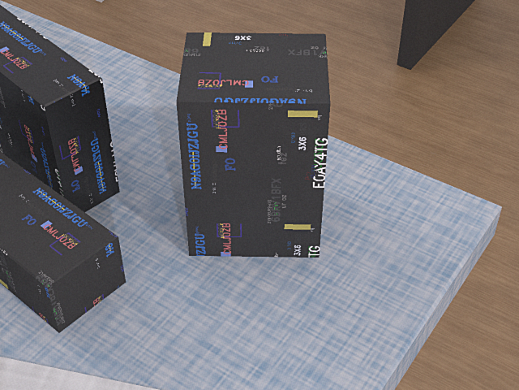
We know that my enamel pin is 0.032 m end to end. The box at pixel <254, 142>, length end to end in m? 0.126 m
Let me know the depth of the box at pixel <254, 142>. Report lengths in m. 0.428 m
